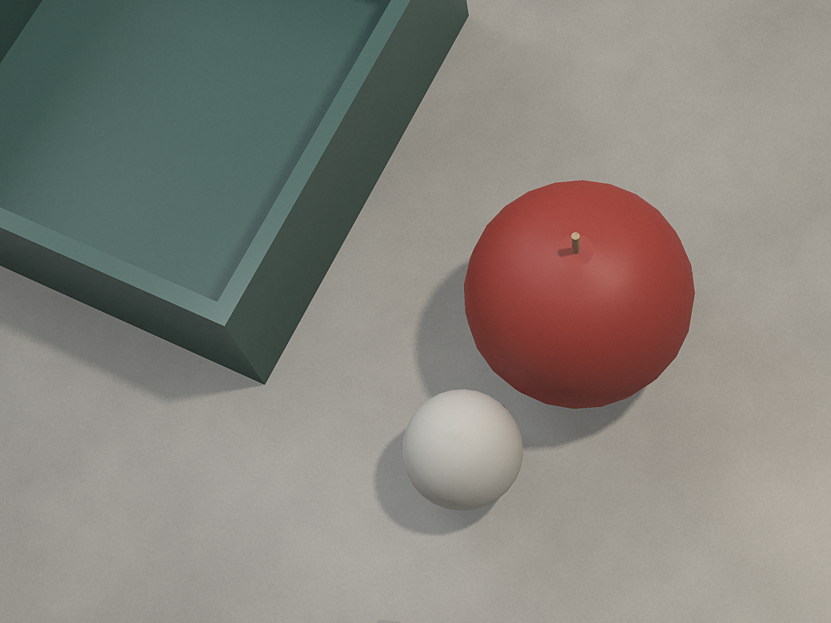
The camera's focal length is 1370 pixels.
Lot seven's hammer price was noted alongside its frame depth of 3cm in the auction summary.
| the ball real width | 4cm. |
